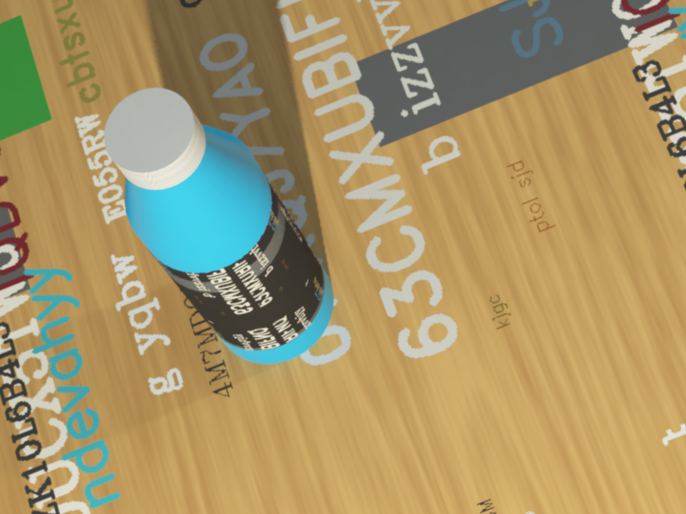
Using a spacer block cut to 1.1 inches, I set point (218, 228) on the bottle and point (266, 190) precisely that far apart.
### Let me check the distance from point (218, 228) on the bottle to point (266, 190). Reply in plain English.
In the real scene, point (218, 228) on the bottle and point (266, 190) are separated by 1.1 inches, point to point.

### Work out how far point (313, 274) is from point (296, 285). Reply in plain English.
The direct distance between point (313, 274) and point (296, 285) works out to 0.6 inches.

